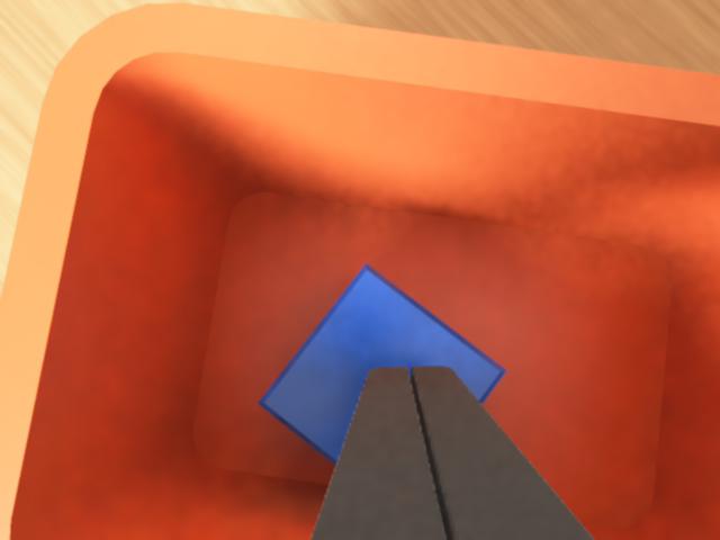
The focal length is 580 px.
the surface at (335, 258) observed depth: 6.5 in.
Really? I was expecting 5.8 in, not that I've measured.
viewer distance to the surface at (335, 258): 6.5 in.
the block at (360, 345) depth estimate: 4.9 in.
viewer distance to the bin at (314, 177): 5.6 in.
